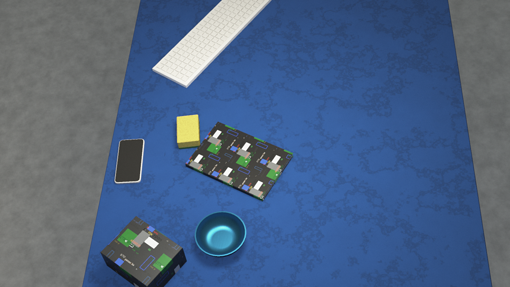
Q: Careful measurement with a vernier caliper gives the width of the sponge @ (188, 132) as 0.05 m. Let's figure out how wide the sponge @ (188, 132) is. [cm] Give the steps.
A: Actual span ≈ 5.0 cm (as stated)
There's nothing to calculate: the width is 5.0 cm.
